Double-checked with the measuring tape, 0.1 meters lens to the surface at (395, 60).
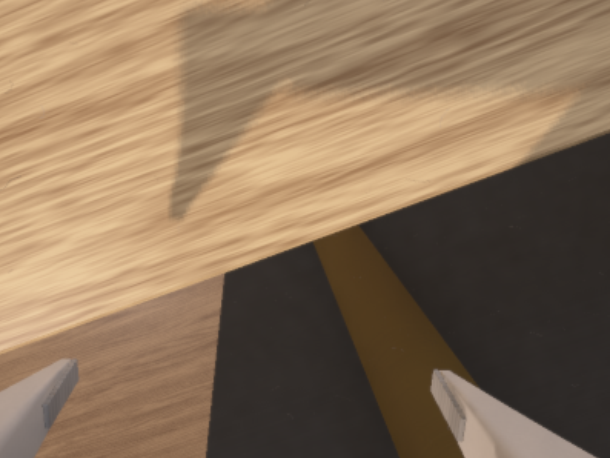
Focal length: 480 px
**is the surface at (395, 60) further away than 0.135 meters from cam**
no

